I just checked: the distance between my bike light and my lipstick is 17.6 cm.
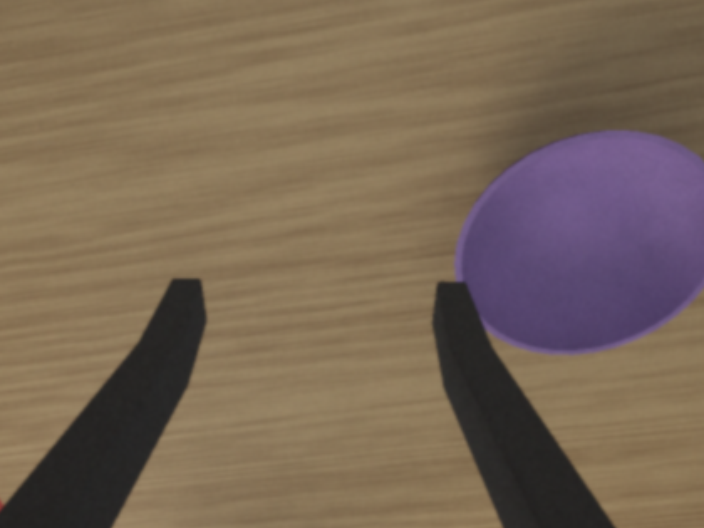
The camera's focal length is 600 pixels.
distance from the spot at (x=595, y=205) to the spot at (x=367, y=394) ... 16.3 cm
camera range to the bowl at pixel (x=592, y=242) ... 28.9 cm
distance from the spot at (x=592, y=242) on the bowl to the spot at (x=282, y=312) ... 15.8 cm
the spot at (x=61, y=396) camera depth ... 35.3 cm
